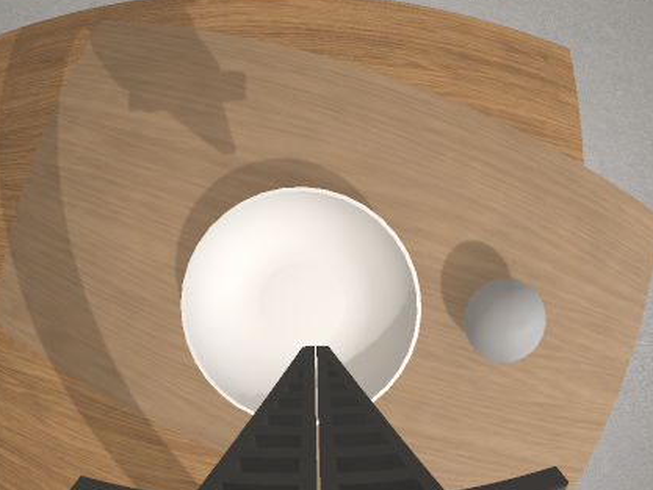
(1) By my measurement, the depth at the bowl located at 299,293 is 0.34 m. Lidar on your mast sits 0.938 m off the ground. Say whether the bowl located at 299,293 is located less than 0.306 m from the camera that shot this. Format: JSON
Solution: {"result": false}
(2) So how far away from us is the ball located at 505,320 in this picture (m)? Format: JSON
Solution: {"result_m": 0.271}
